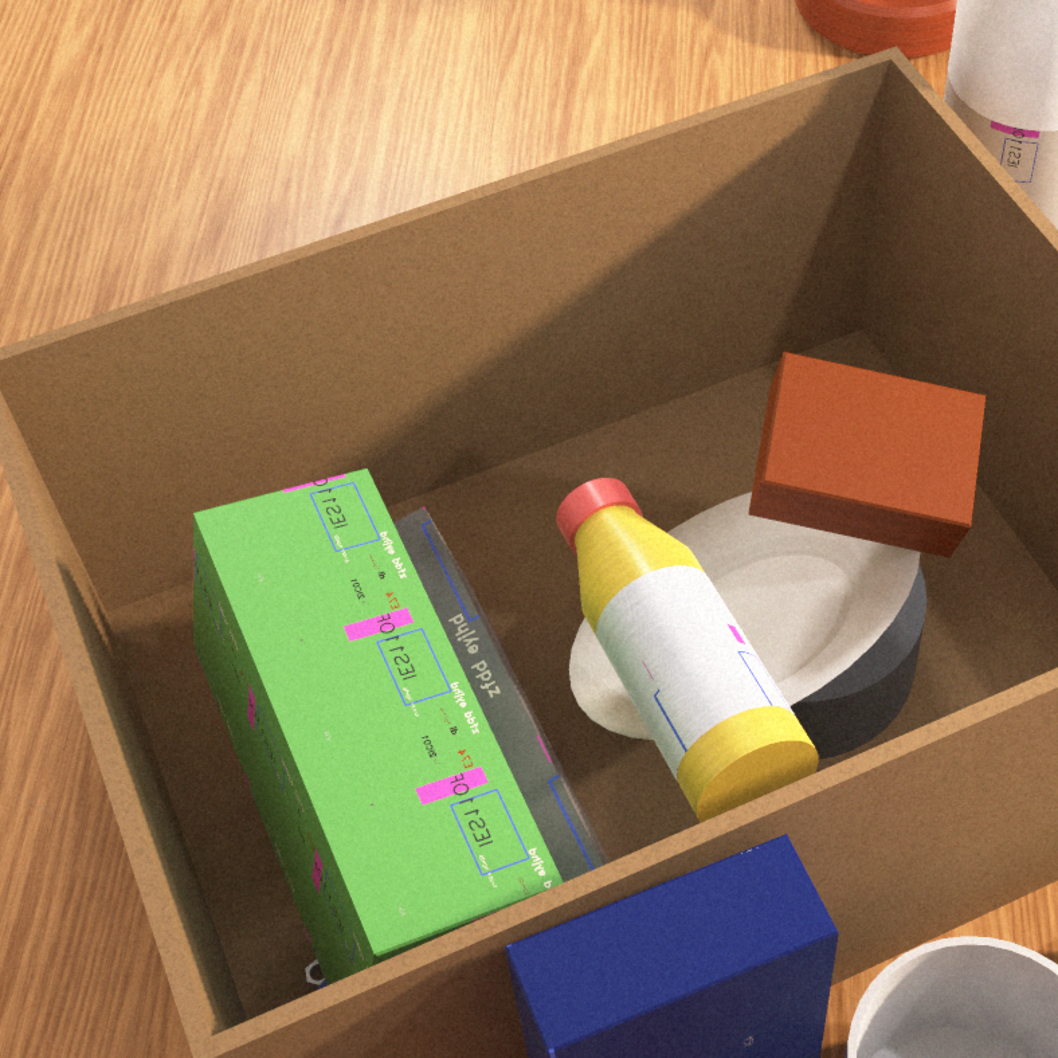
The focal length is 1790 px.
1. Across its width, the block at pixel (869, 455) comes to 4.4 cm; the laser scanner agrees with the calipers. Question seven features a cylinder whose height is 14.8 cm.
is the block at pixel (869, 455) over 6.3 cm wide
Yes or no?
no
